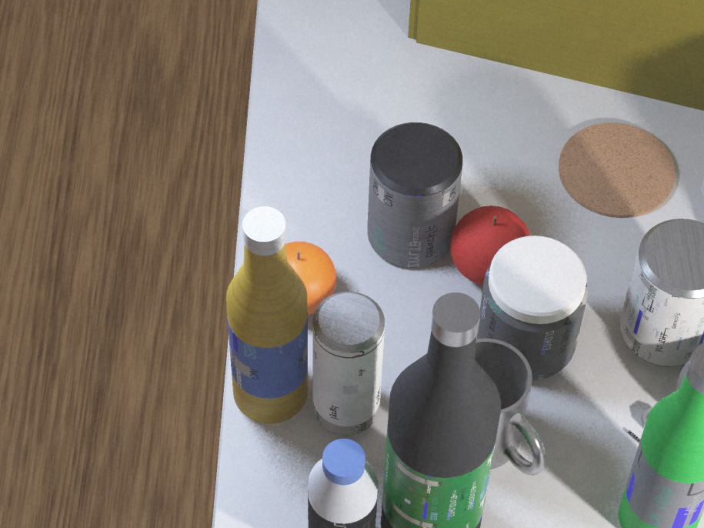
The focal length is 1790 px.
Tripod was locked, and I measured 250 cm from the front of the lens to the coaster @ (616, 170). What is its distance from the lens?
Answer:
250 cm
